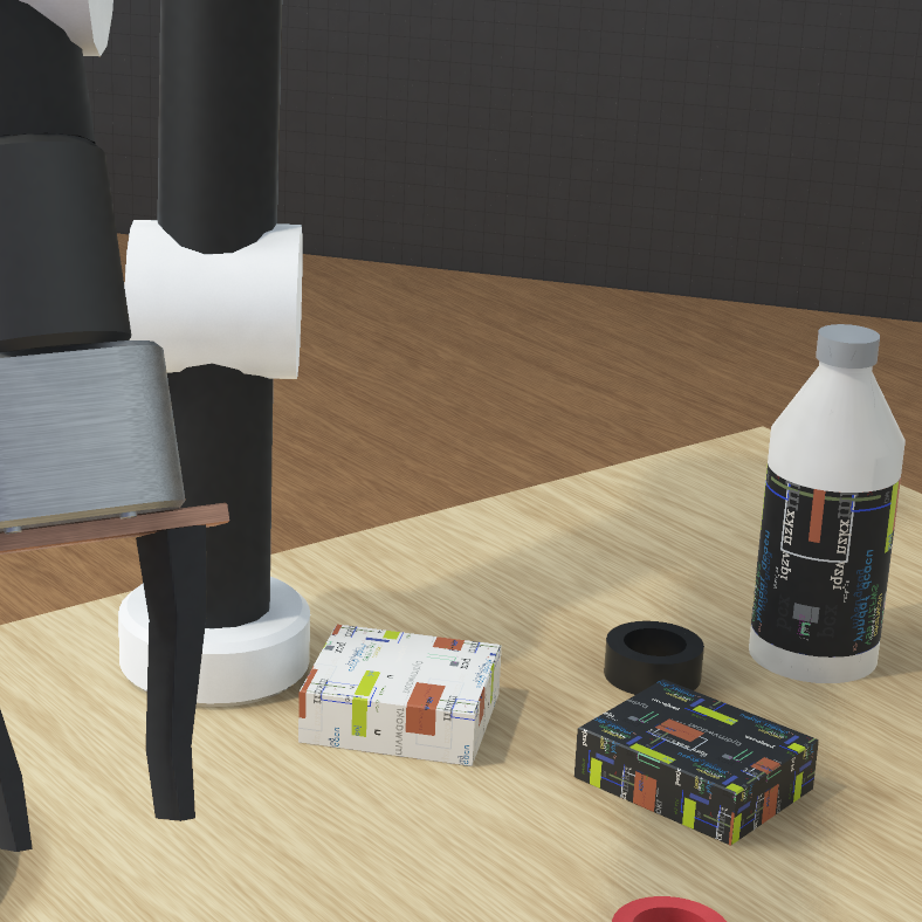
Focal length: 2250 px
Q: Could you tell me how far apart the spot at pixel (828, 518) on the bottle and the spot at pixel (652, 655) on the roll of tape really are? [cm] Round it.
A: 11
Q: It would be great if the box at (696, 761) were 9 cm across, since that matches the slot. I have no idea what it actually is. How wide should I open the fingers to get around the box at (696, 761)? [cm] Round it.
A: 10
